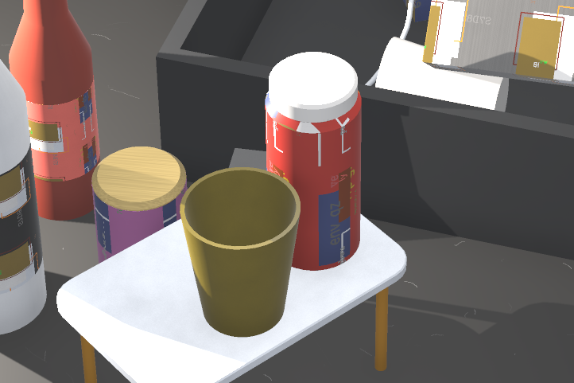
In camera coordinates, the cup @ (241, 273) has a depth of 5ft.
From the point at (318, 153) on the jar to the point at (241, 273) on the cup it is 0.3ft.
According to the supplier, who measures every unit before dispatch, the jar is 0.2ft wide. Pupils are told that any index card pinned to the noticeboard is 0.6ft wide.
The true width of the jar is 0.2ft.
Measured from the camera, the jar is 5ft away.
